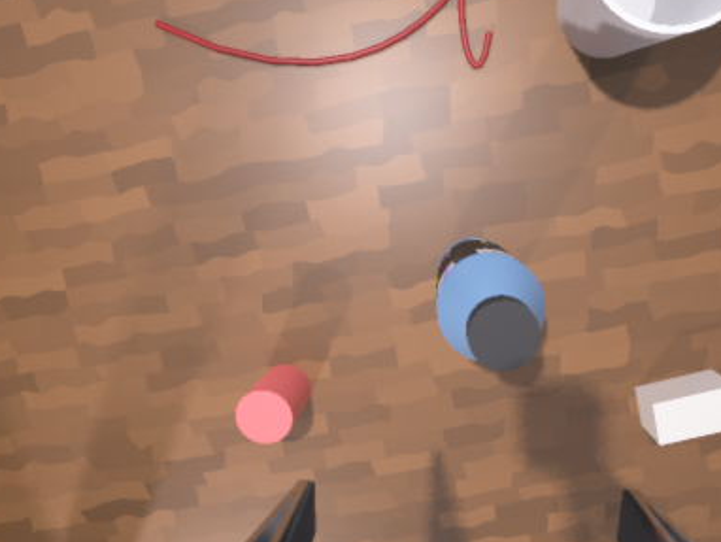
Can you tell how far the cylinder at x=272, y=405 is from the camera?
36.6 cm
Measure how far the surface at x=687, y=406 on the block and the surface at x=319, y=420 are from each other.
26.4 cm
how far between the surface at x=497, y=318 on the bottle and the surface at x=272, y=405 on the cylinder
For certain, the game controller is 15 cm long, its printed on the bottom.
19.4 cm
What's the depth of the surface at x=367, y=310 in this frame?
40.9 cm
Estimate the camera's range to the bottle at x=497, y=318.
22.3 cm
